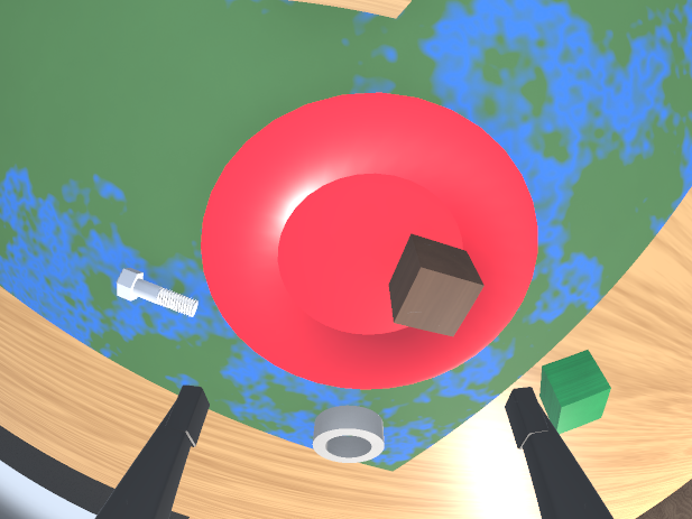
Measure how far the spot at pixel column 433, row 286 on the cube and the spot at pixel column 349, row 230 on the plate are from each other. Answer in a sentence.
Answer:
As the crow flies, the spot at pixel column 433, row 286 on the cube to the spot at pixel column 349, row 230 on the plate is 4.6 centimetres.
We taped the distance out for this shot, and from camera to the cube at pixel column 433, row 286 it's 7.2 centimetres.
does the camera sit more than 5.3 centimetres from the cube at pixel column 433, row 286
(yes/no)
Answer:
yes
